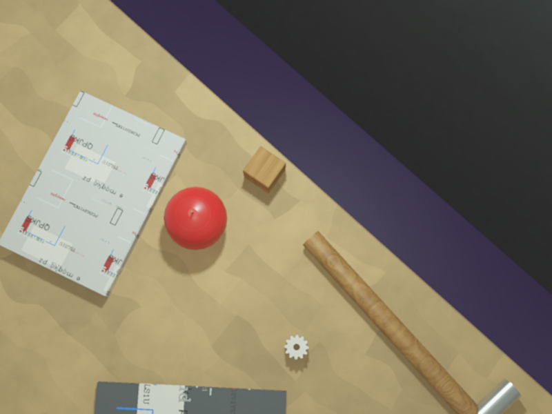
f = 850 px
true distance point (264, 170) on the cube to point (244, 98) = 105.1 centimeters
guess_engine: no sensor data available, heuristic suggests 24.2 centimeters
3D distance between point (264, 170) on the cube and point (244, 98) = 105.1 centimeters
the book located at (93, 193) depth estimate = 99.8 centimeters
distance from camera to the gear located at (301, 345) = 96.4 centimeters
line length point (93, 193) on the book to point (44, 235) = 7.4 centimeters
